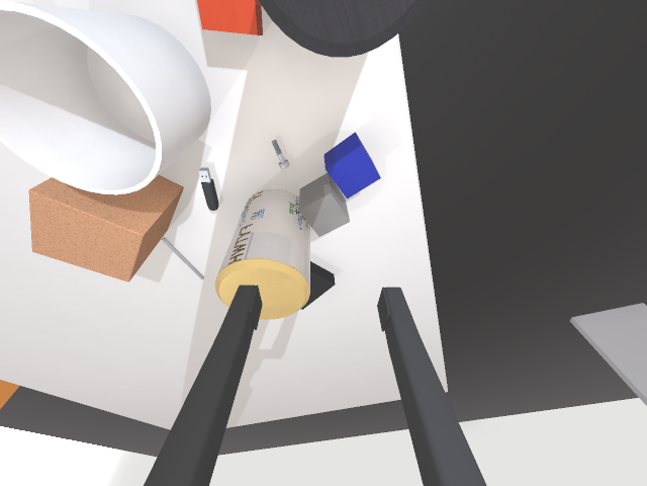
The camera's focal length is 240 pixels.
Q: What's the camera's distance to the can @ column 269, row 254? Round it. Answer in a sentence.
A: In camera coordinates, the can @ column 269, row 254 has a depth of 17 centimeters.
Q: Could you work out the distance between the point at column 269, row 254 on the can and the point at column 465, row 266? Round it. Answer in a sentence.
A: The distance from the point at column 269, row 254 on the can to the point at column 465, row 266 is 139 centimeters.
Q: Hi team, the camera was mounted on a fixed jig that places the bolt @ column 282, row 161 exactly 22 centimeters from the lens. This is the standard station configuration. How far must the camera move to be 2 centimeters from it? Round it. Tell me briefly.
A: It works out to 20 centimeters.
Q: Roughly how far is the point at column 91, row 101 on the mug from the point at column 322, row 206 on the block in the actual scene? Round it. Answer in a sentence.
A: From the point at column 91, row 101 on the mug to the point at column 322, row 206 on the block it is 19 centimeters.
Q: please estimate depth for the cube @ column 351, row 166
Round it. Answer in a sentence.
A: The camera sees the cube @ column 351, row 166 at a depth of 20 centimeters.
